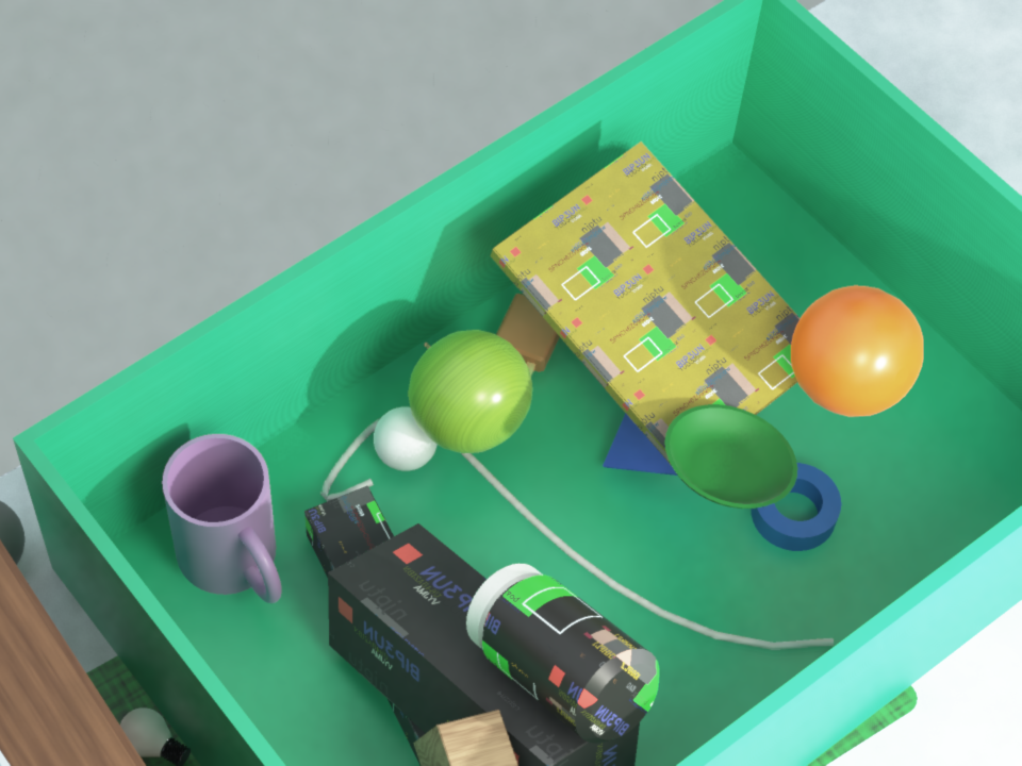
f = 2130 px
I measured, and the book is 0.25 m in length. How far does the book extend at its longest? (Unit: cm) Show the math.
True span = 25.0 cm (your figure)
Answer: 25.0 cm
